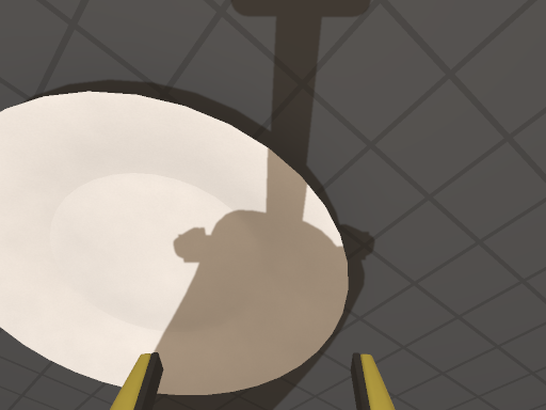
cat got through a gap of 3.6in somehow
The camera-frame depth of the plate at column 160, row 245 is 7.9in.
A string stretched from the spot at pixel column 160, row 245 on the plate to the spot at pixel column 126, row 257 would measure 0.9in.
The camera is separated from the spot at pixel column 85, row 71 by 6.1in.
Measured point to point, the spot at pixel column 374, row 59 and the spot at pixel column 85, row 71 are 4.5in apart.
